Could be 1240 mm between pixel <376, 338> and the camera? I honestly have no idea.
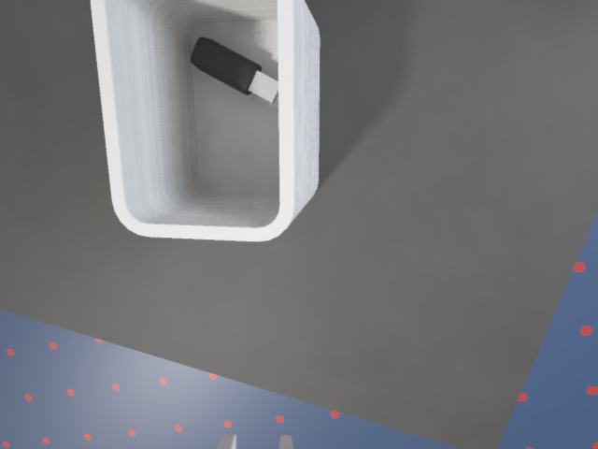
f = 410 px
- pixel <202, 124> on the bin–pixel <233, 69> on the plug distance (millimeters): 43
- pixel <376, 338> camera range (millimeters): 282
